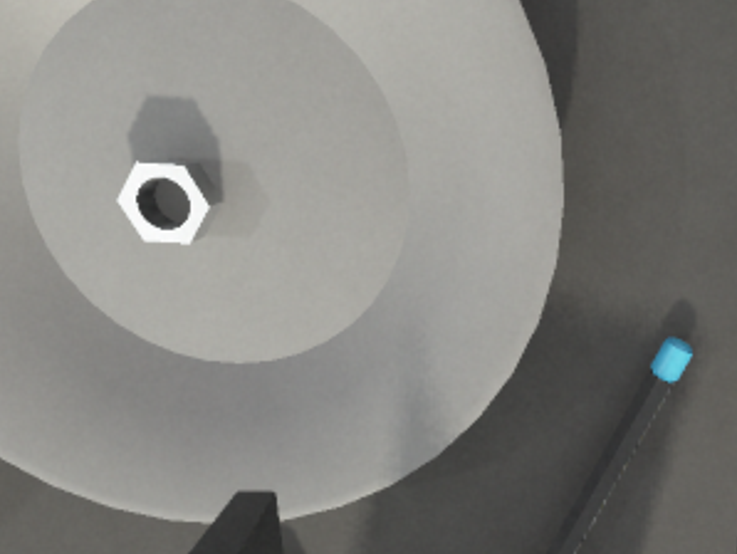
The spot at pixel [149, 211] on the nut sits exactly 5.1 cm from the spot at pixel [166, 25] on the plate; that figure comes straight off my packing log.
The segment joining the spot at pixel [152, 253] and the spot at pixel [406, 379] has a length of 8.5 cm.
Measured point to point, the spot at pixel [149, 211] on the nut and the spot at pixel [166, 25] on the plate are 5.1 cm apart.
